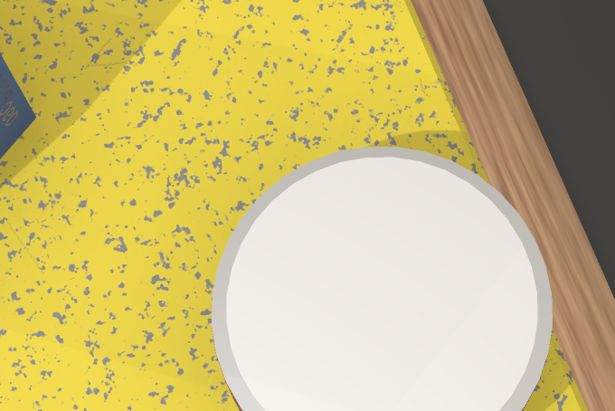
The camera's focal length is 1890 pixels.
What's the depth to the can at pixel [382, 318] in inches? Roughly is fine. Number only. 18
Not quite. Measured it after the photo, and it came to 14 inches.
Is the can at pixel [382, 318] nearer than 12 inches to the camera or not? no
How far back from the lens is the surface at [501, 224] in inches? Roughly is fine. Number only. 14
